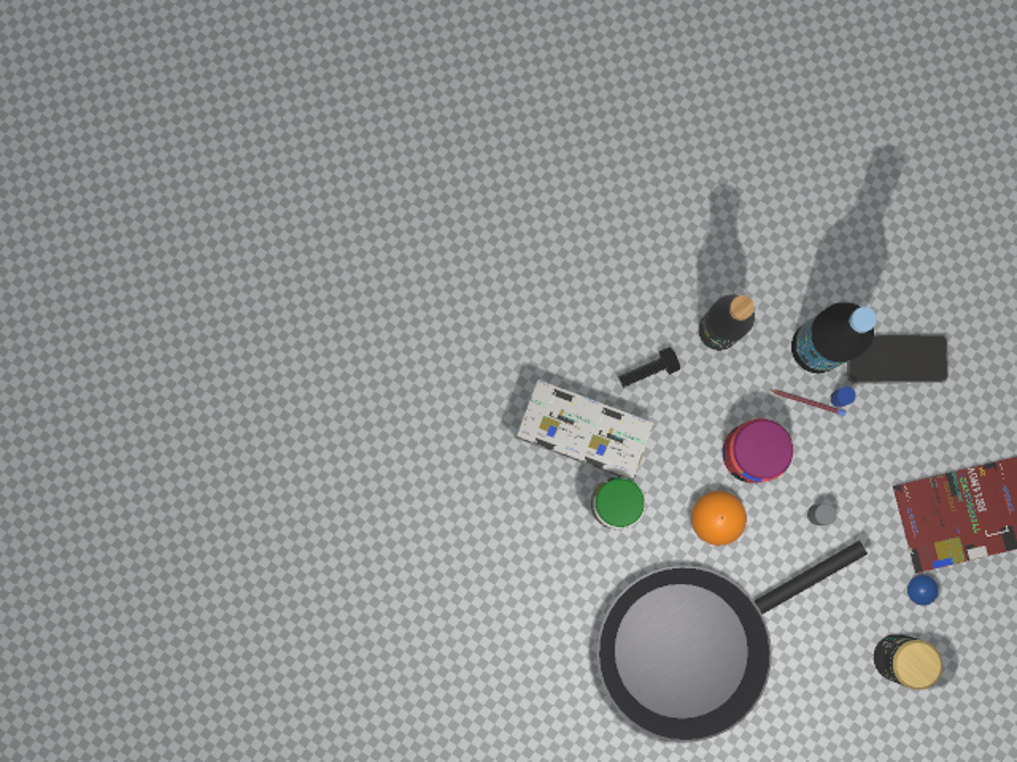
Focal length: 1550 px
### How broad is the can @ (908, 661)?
Edge to edge, the can @ (908, 661) spans 6 centimeters.

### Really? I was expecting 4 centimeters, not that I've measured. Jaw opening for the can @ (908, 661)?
The width across the can @ (908, 661) works out to 6 centimeters.

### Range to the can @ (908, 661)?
The can @ (908, 661) has a depth from the camera of 205 centimeters.

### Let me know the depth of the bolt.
The z-distance from the camera to the bolt is 219 centimeters.

